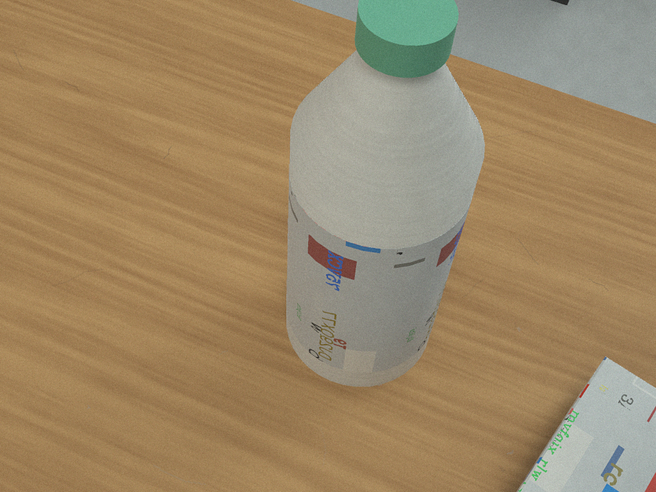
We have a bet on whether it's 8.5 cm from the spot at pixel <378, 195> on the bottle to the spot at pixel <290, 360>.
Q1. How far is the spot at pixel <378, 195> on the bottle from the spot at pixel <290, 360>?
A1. around 14.2 cm

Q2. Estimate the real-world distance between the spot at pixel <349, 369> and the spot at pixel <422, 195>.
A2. around 12.3 cm

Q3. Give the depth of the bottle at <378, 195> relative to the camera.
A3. around 28.9 cm

